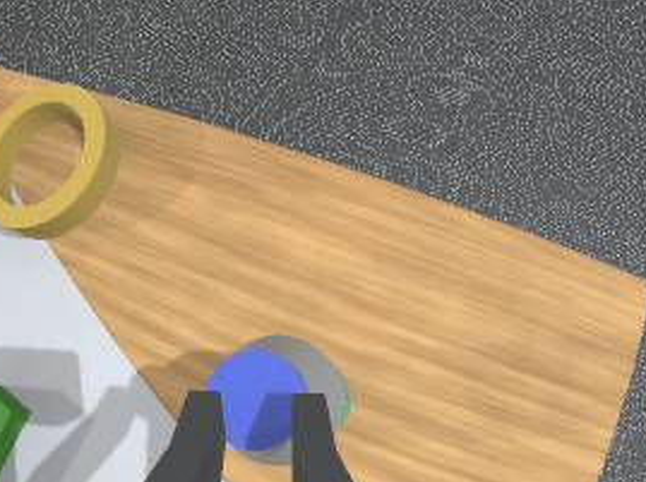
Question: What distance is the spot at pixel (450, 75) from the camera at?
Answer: It's roughly 54.9 in from the lens.

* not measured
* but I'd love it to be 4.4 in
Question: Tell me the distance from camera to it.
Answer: The camera is 54.9 in from the spot at pixel (450, 75).

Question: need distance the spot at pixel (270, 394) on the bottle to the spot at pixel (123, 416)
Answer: approx 6.8 in

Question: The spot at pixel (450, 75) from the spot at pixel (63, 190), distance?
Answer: roughly 50.3 in

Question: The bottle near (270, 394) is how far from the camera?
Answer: 5.9 in from the camera.

